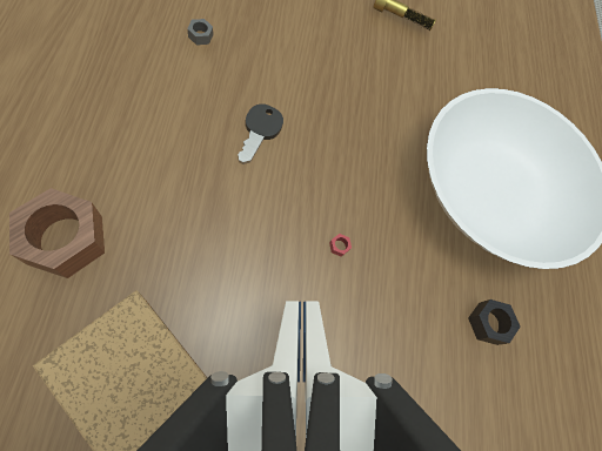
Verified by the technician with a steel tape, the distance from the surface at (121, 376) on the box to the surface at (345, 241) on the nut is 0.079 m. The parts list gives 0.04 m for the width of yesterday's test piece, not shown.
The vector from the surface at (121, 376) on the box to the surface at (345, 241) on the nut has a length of 0.079 m.
